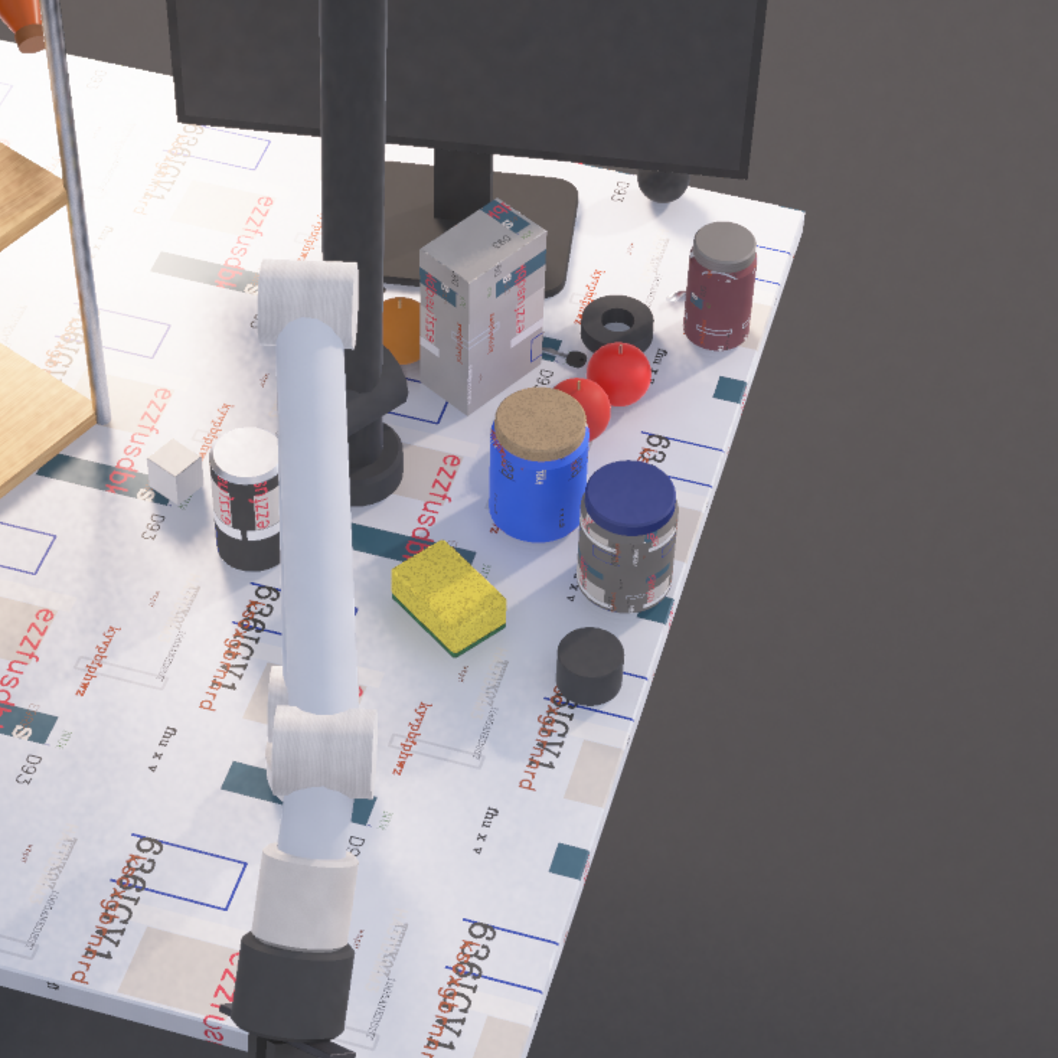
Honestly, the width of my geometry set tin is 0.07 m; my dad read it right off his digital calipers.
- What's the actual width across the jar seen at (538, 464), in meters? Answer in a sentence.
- I'd say 0.08 m.
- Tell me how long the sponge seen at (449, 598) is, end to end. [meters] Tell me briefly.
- Around 0.1 m, longest side.
